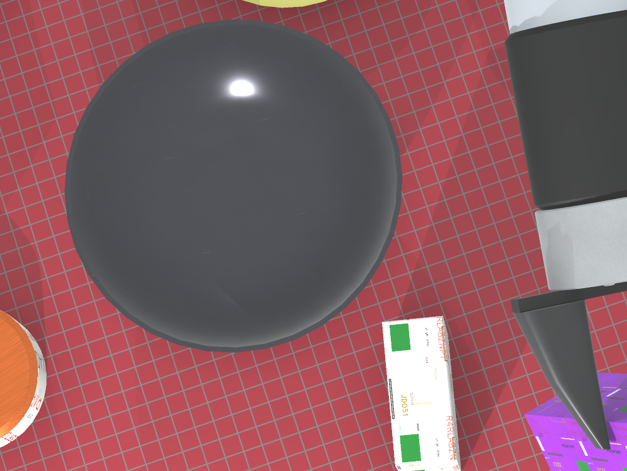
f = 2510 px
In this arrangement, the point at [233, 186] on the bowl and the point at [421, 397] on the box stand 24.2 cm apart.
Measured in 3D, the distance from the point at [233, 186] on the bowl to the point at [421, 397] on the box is 24.2 cm.
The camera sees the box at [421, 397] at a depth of 175.4 cm.
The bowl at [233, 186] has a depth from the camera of 188.7 cm.
